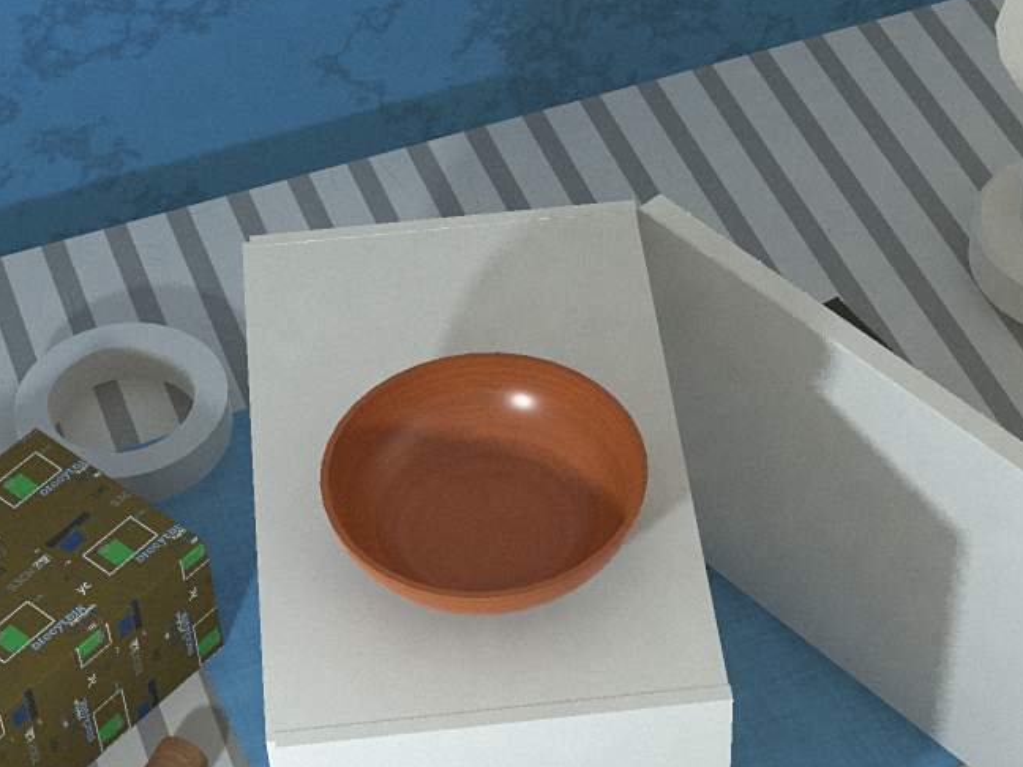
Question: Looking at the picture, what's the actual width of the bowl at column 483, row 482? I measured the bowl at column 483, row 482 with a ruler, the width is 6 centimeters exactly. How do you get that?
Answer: Real span = 6.0 cm (from the question)
So the width is 6.0 cm.
